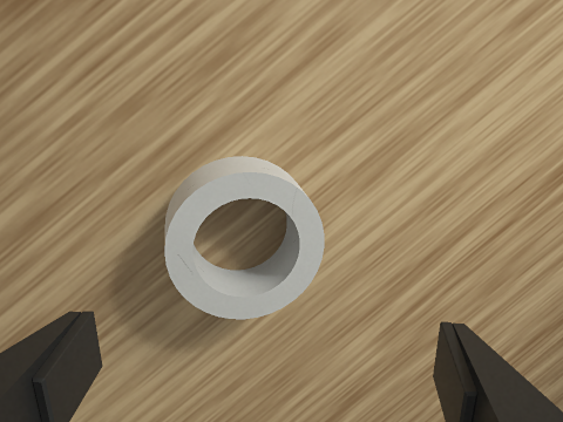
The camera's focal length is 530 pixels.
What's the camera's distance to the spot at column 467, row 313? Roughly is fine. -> approx. 21 centimeters
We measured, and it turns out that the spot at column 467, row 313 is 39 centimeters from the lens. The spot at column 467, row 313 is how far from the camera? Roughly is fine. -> 39 centimeters
